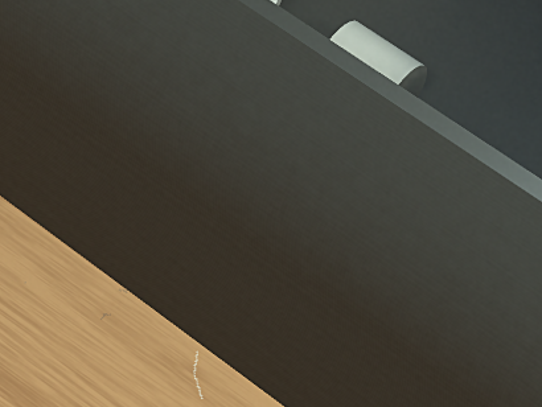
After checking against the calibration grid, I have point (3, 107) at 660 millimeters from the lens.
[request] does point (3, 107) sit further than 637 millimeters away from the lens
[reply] Yep.
